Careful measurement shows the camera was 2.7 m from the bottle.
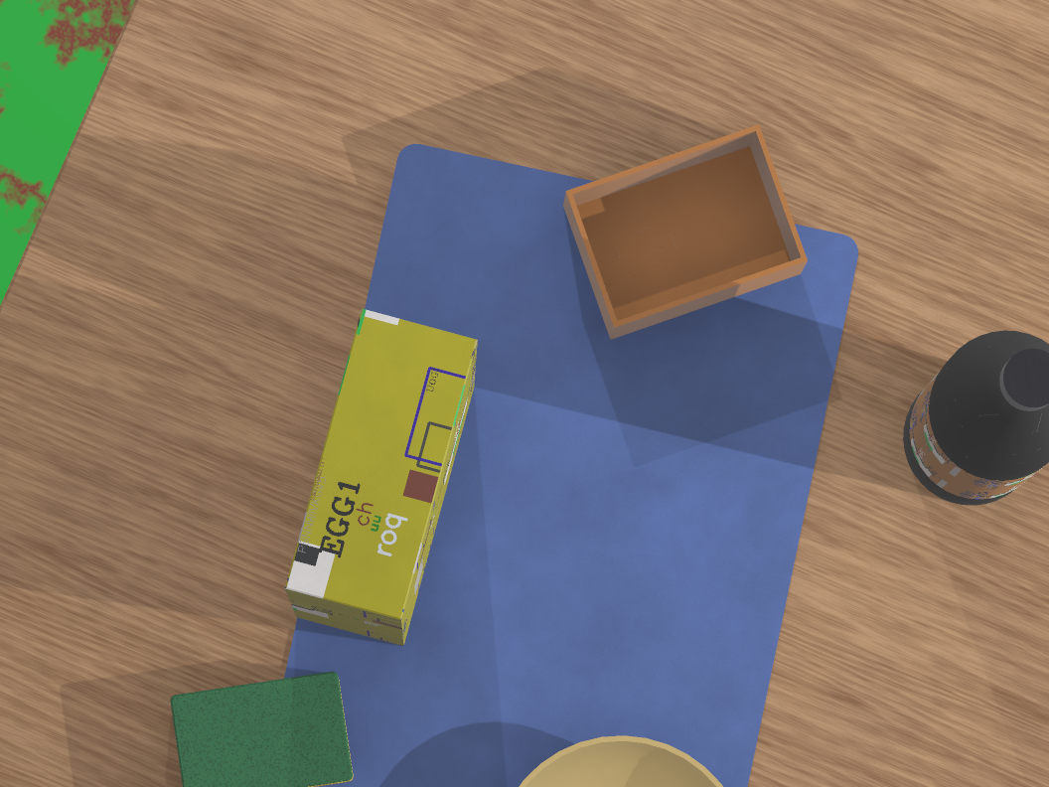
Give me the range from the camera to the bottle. 2.7 m
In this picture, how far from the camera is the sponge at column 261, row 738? 2.9 m
